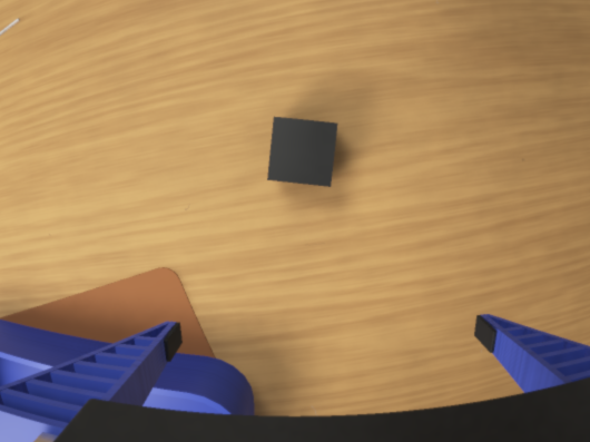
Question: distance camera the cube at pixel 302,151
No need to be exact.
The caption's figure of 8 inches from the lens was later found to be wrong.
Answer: 9 inches.

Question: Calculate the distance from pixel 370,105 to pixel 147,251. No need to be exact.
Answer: 7 inches.

